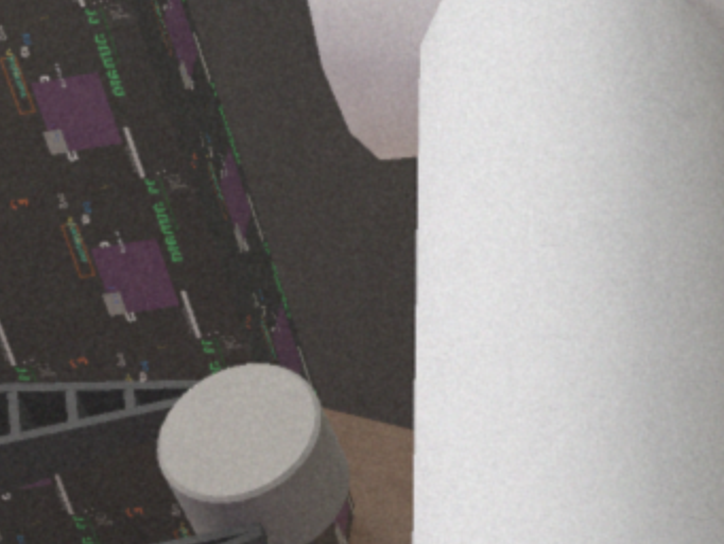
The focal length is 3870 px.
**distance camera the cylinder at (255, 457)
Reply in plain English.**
The depth is 898 mm.

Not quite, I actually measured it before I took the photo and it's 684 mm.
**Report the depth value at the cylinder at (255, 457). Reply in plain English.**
684 mm from the camera.

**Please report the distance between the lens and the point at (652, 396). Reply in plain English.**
It's 371 mm away.

